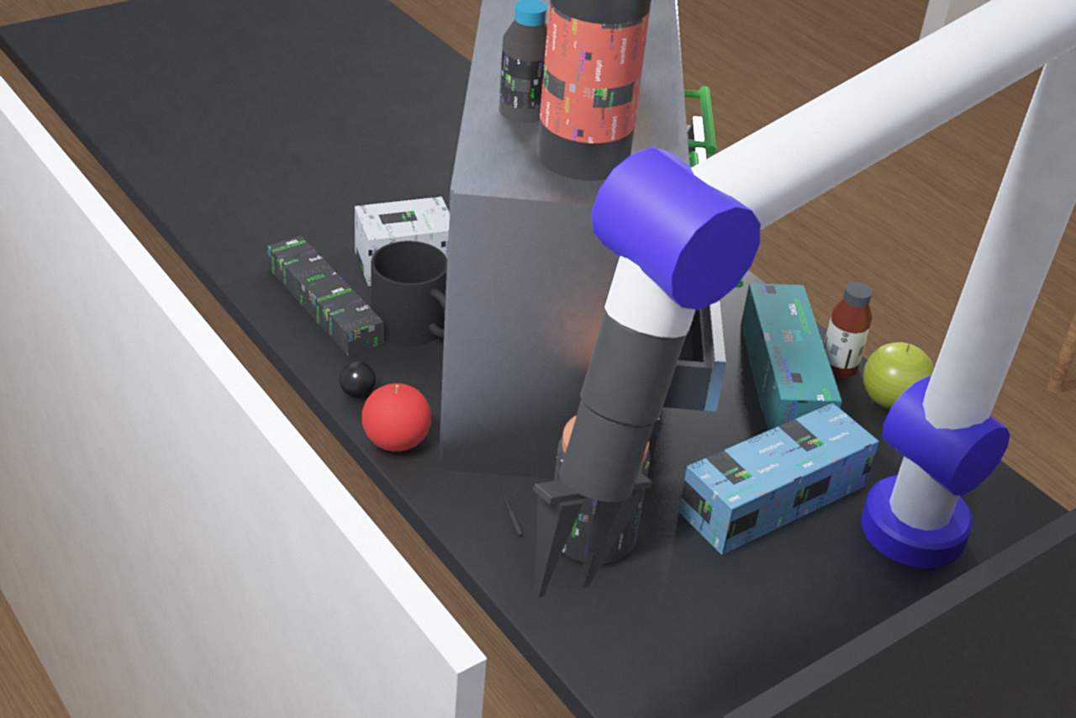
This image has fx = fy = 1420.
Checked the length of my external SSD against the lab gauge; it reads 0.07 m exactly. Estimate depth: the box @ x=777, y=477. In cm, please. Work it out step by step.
True size ≈ 21.4 cm
Opposite edges: (686, 519), (868, 432)
Apparent size = √((868 − 686)² + (519 − 432)²) = 202 px
Distance from the camera = focal length × true size / apparent size = 1420 × 21.4 / 202 = 150.4 cm
